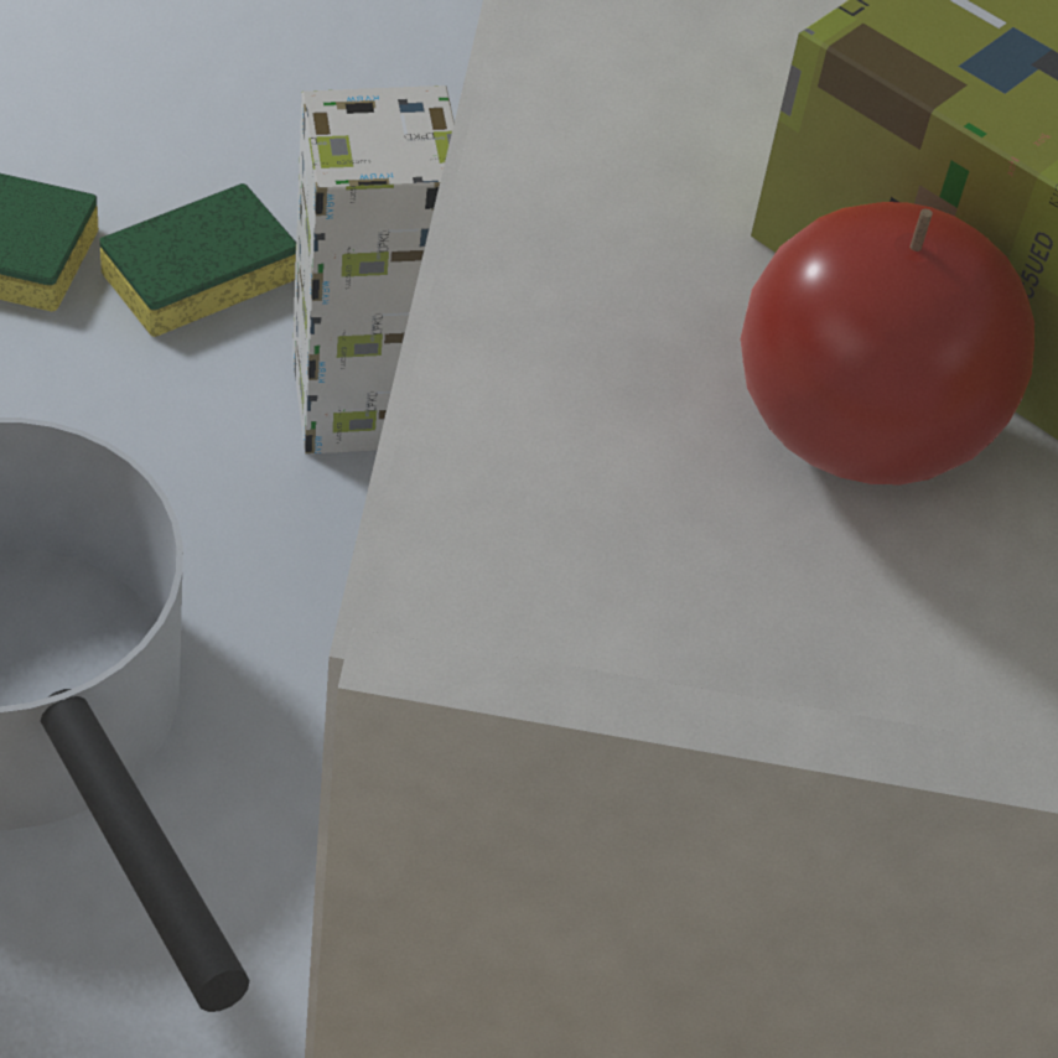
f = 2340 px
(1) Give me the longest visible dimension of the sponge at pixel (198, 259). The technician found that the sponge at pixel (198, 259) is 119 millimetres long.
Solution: 119 millimetres
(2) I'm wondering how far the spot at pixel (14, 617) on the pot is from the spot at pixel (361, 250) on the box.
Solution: about 296 millimetres
